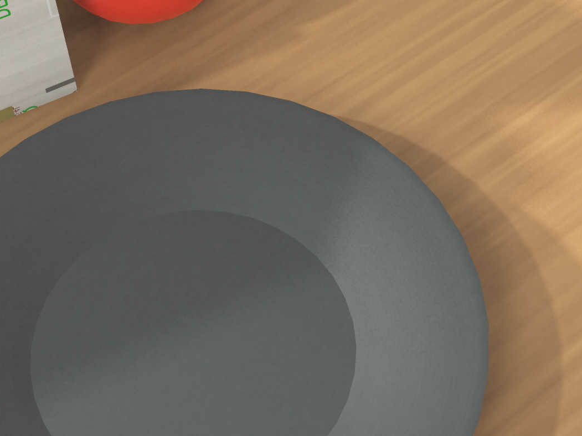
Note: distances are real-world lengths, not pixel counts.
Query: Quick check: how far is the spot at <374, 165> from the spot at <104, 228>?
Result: 89 mm
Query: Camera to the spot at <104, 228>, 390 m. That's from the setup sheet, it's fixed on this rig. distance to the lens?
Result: I think there's been a mix-up: it looks like 389 mm, not 390 m.
